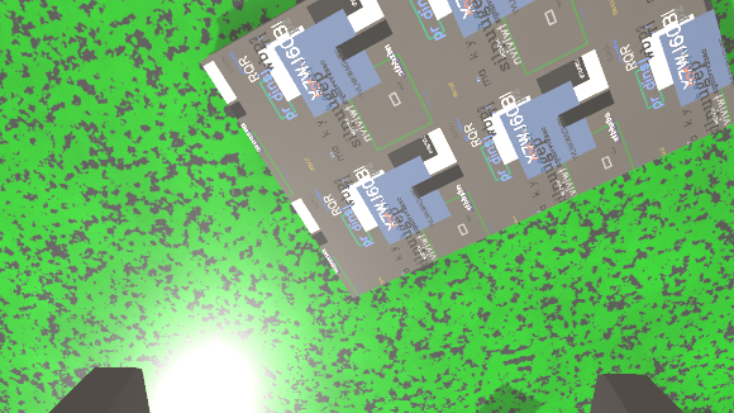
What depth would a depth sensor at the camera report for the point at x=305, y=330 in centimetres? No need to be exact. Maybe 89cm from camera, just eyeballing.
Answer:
The camera is 39cm from the point at x=305, y=330.
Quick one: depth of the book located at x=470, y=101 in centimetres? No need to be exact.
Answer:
Somewhere near 30cm.
